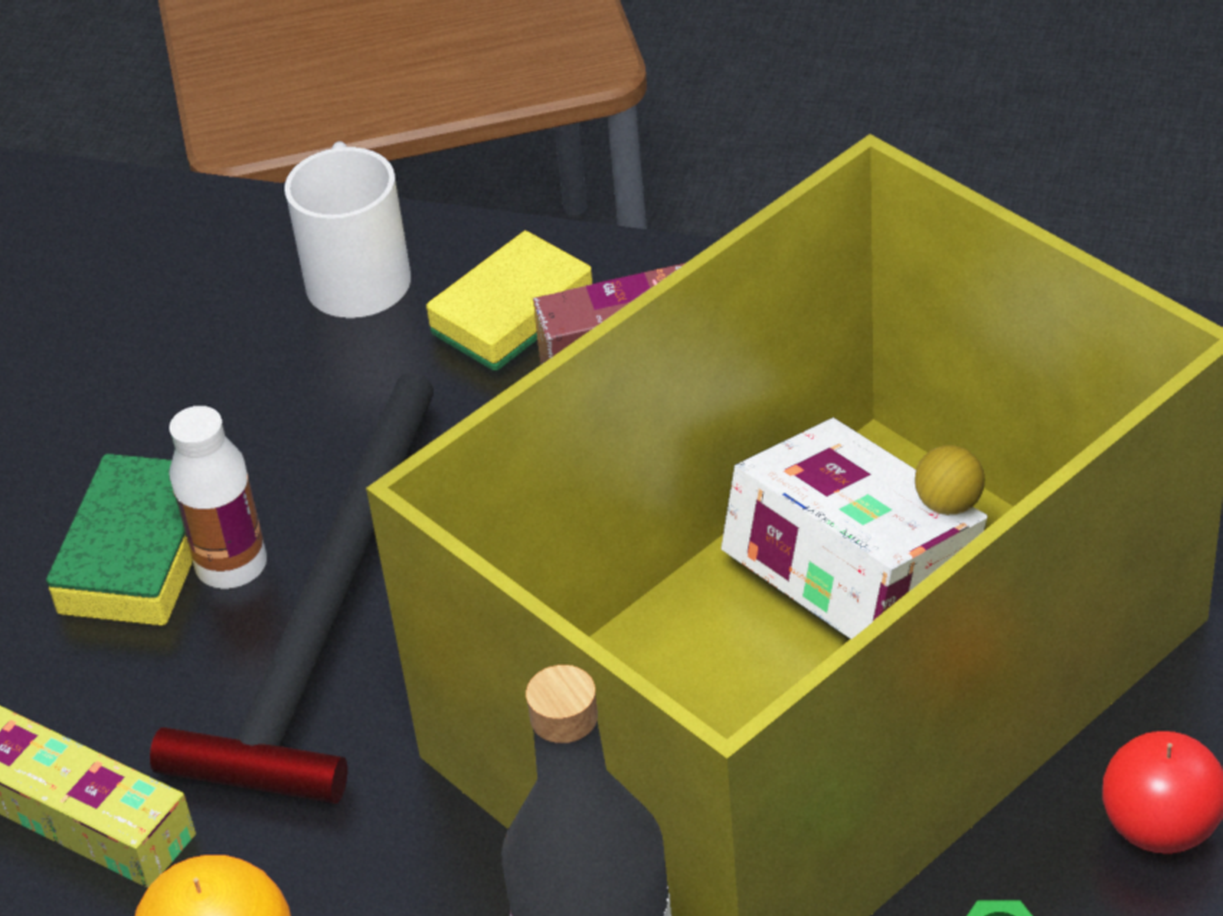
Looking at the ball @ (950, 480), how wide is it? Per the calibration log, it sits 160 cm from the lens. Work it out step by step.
Distance from the camera ~ 160.0 cm (as stated)
Opposite edges: (918, 464), (980, 495)
Size in the image = sqrt((980 - 918)**2 + (495 - 464)**2) = 69 px
Focal length ~ 2760 px
Actual size = distance from the camera * size in the image / focal length = 160.0 * 69 / 2760 = 4.0 cm
